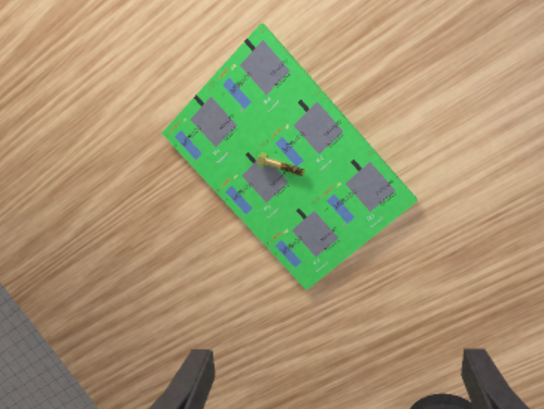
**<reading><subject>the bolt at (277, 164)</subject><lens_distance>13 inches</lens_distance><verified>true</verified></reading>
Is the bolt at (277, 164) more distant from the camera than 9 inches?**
yes

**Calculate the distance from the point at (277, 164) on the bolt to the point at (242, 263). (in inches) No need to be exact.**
roughly 4 inches

